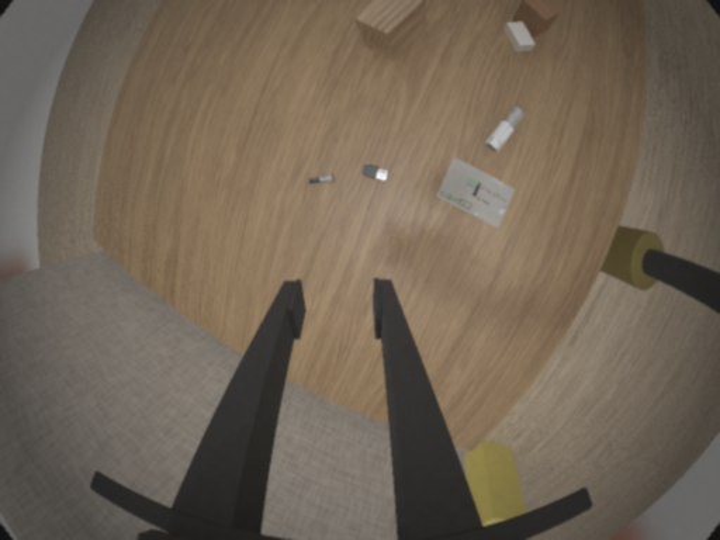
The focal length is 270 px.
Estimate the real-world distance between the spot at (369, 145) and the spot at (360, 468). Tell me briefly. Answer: About 18.2 inches apart.
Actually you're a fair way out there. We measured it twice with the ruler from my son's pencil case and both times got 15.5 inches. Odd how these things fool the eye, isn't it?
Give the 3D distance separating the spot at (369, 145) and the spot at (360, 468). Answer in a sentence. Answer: It comes to 15.5 inches.
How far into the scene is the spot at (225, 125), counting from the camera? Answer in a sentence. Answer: That's 11.4 inches.
